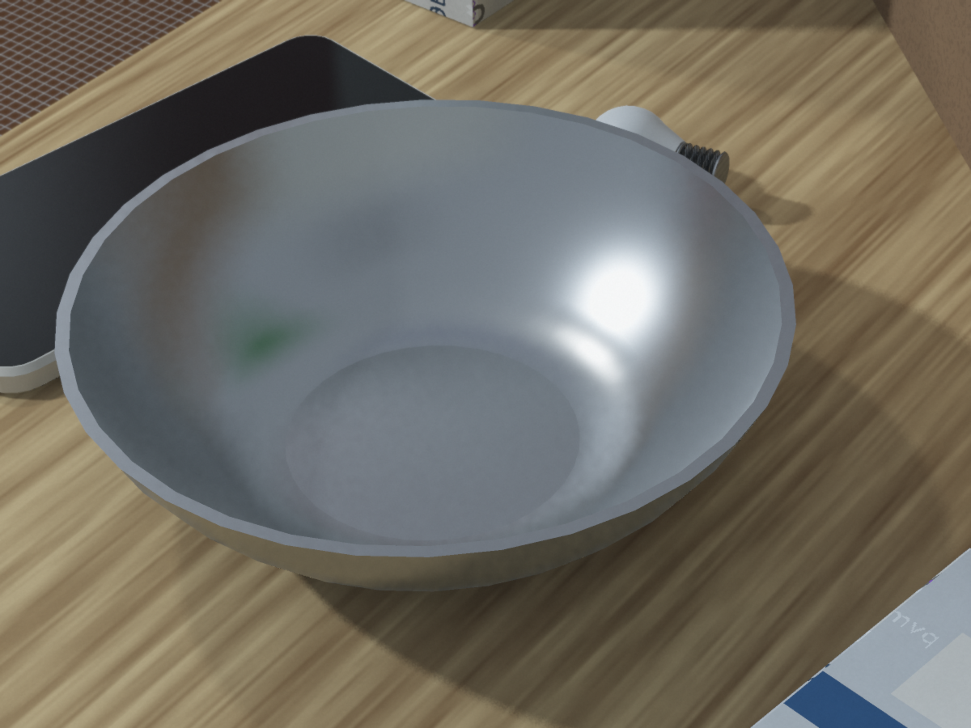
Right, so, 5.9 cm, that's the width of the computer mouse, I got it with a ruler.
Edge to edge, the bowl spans 15.6 cm.
